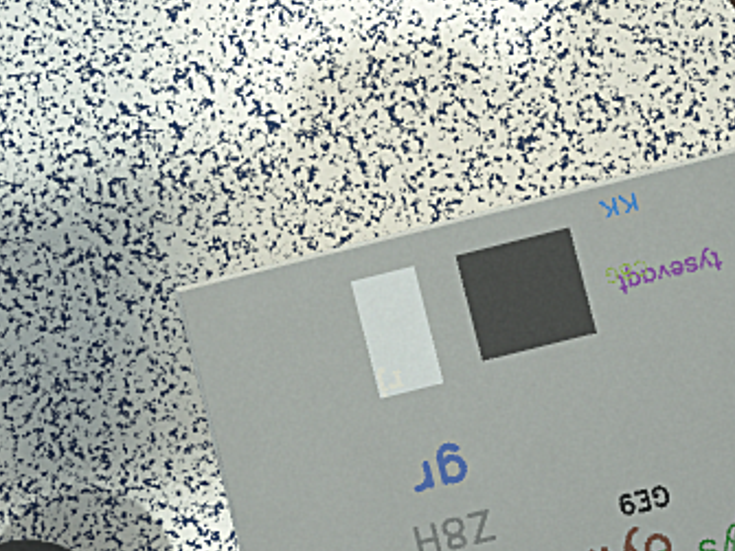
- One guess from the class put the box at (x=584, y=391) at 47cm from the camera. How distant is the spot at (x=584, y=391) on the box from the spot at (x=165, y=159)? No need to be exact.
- 13cm
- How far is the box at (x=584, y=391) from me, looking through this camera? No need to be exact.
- 18cm
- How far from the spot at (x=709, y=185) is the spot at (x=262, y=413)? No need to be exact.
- 7cm
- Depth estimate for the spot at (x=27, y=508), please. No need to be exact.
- 27cm
